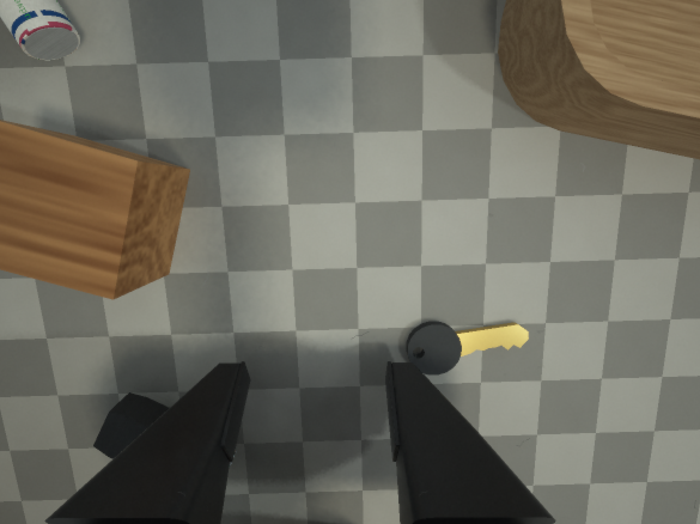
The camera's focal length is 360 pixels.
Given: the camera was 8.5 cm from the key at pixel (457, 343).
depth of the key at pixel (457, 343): 8.5 cm
